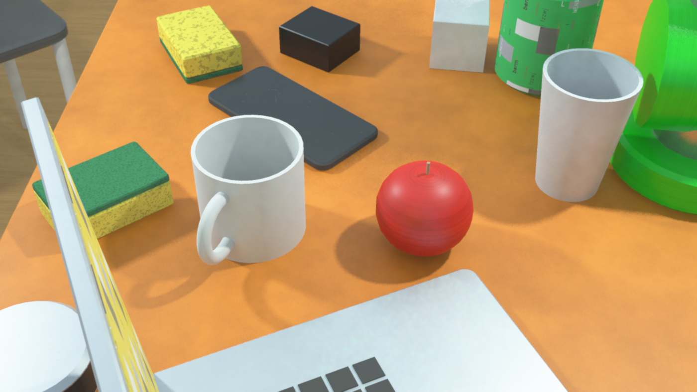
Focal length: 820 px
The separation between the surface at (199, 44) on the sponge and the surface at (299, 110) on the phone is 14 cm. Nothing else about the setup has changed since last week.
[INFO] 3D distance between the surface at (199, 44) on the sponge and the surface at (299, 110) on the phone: 14 cm
